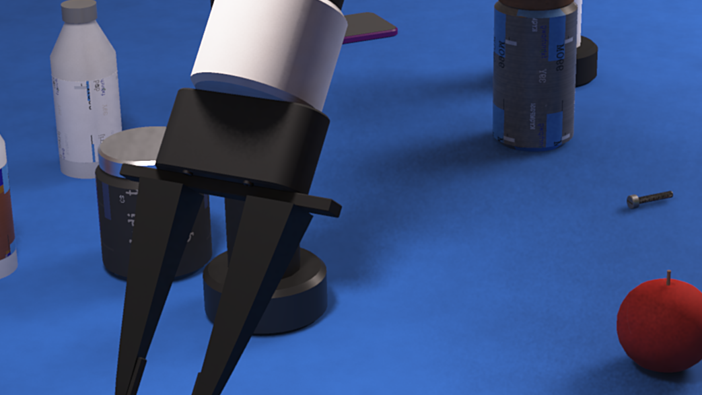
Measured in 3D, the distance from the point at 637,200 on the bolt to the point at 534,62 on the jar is 16.7 cm.
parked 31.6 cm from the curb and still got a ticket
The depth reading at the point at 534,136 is 149.6 cm.
